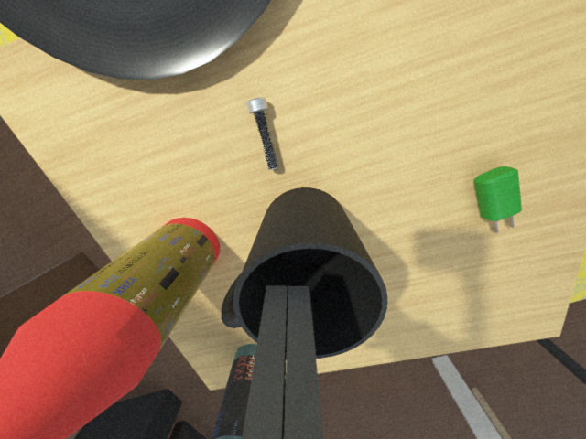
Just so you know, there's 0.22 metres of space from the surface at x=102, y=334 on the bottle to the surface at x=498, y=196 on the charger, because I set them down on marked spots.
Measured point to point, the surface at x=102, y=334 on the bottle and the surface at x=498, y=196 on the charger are 0.22 metres apart.
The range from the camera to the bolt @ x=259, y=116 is 0.12 metres.
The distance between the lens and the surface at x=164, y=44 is 0.11 metres.
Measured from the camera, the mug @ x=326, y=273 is 0.15 metres away.
